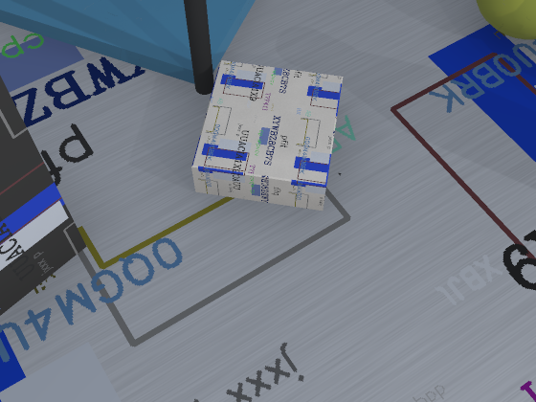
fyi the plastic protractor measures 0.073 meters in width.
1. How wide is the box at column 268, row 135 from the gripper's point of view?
It measures about 0.077 meters.
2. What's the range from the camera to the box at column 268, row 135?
Its depth is about 0.385 meters.
